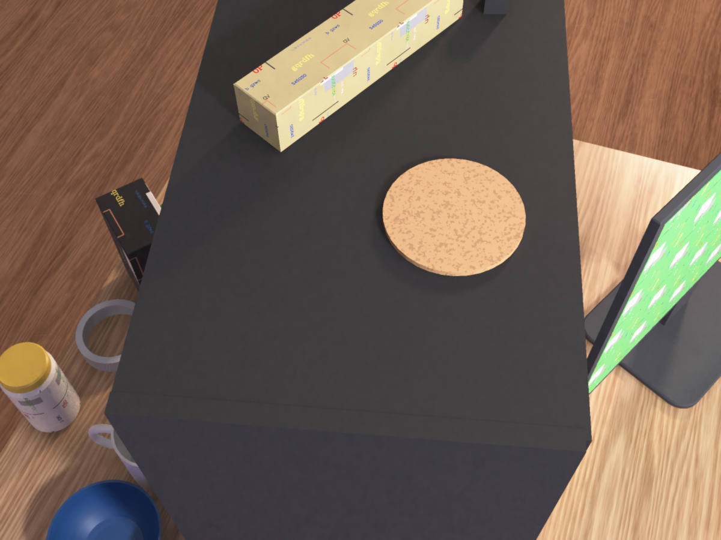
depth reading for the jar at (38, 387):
944 mm.
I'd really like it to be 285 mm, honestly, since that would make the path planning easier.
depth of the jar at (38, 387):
944 mm.
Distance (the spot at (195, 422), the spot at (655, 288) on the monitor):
473 mm.
